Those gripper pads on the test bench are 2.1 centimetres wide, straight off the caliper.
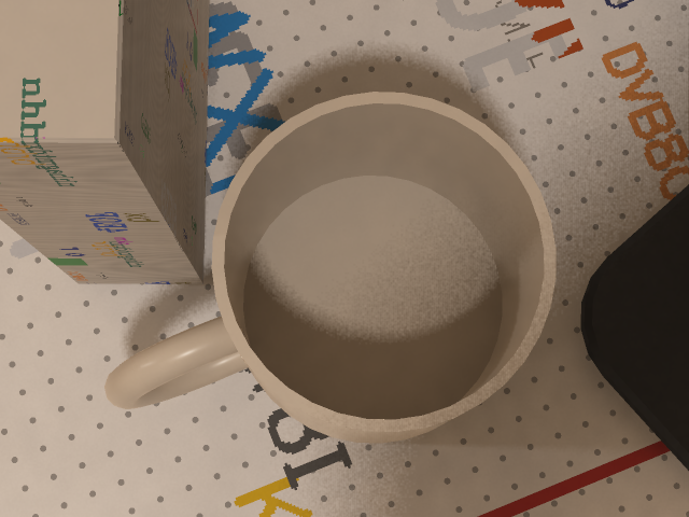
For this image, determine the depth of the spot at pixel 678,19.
Its depth is about 44.4 centimetres.
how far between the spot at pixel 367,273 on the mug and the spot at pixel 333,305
1.4 centimetres
